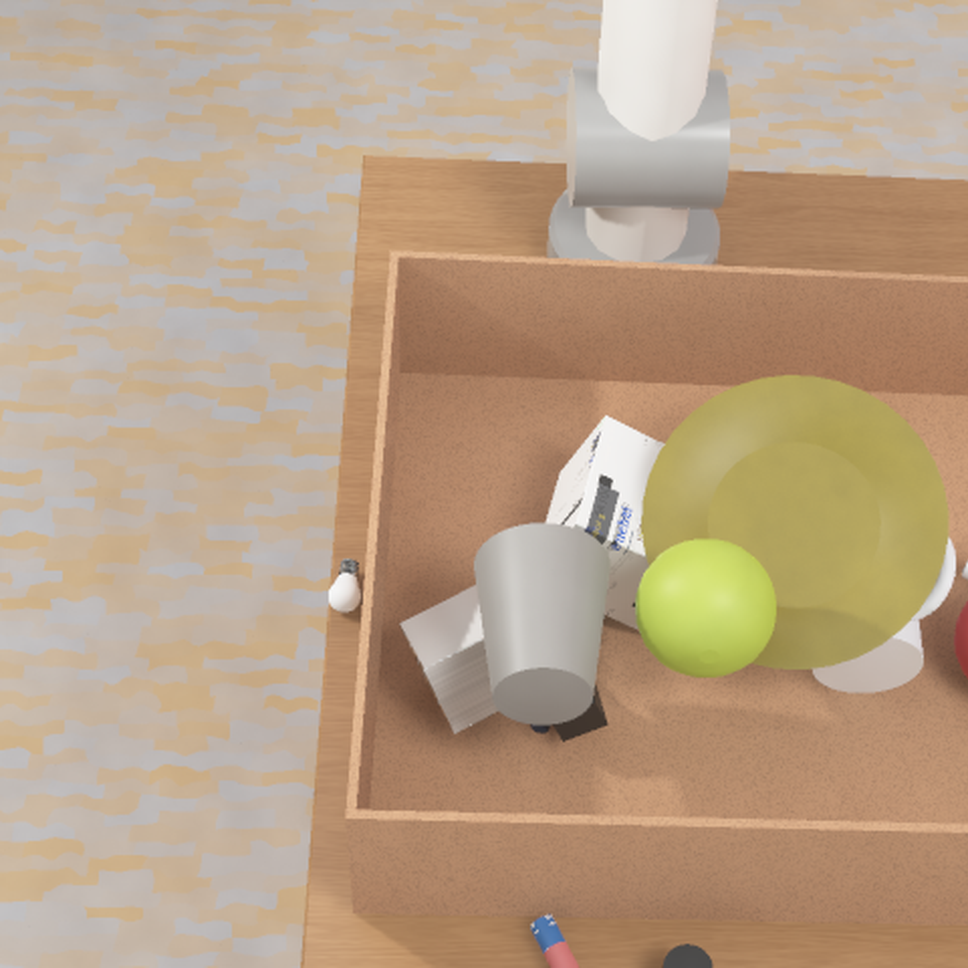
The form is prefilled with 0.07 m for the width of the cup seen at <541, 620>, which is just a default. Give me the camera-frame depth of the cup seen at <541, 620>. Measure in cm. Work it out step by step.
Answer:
True span ≈ 6.8 cm
Edge pixels: (480, 616), (600, 631)
Span in the image = √((600 − 480)² + (631 − 616)²) = 121 px
Focal length ≈ 1980 px
Depth = focal length × true span / span in the image = 1980 × 6.8 / 121 = 111.3 cm
